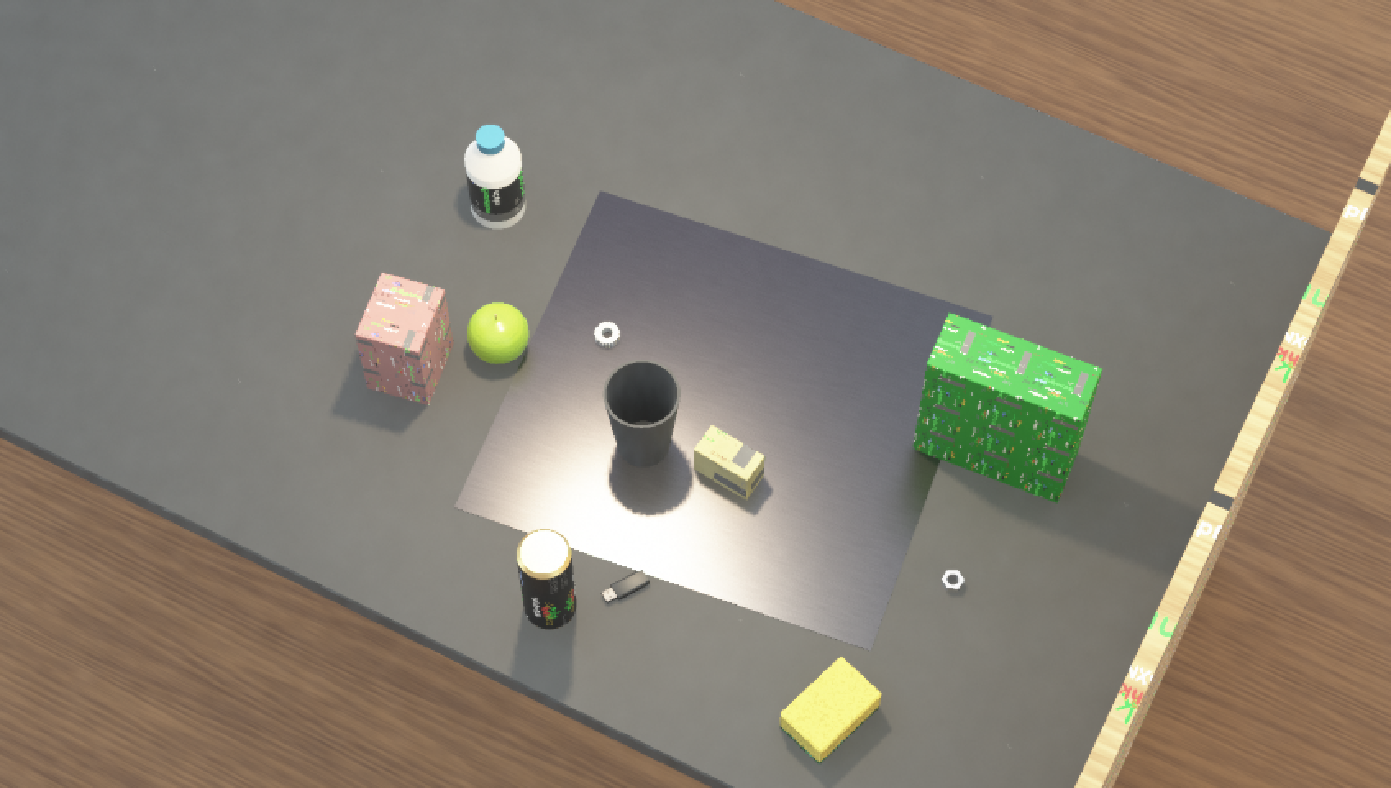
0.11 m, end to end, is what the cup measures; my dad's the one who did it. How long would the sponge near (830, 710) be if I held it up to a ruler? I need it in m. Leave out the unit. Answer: 0.09
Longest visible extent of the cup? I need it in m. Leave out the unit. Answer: 0.11
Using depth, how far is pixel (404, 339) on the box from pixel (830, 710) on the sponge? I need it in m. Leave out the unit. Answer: 0.54
